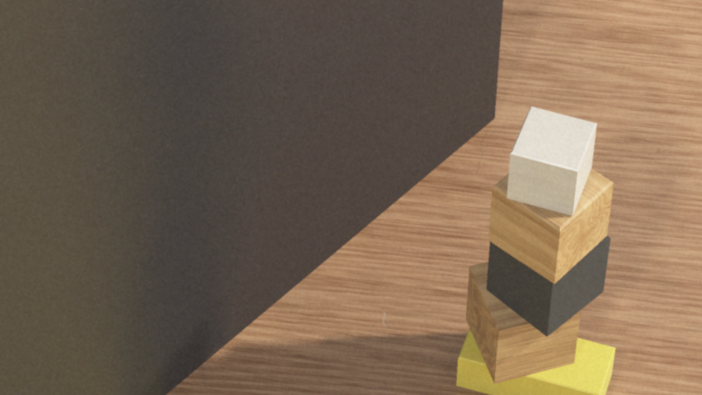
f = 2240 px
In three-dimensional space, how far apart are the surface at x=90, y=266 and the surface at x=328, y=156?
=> Roughly 135 millimetres in a straight line.
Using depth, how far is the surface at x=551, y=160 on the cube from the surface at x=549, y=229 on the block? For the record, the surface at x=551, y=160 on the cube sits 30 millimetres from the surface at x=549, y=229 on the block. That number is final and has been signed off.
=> That's given as 30 millimetres.
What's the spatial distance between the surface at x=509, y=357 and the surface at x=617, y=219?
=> I get 121 millimetres.
